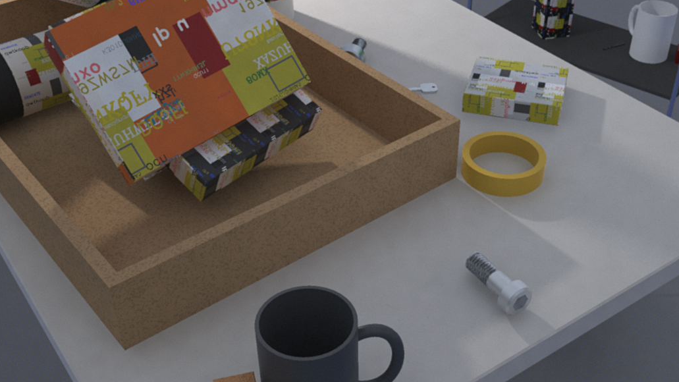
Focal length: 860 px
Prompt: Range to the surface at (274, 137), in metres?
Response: 0.91 meters

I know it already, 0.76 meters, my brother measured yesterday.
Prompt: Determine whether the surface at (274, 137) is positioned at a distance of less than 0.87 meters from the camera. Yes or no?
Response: yes

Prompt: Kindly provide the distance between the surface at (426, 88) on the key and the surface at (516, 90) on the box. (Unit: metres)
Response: 0.1 meters

